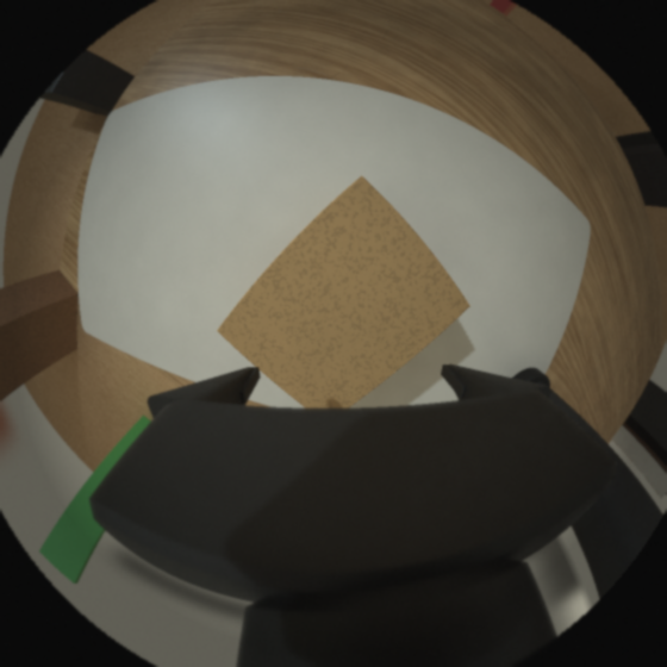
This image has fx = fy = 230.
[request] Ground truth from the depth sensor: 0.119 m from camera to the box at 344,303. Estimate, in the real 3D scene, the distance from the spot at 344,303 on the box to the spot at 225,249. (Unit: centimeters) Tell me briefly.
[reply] The distance from the spot at 344,303 on the box to the spot at 225,249 is 10.3cm.
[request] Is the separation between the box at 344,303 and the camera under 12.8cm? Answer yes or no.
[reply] yes
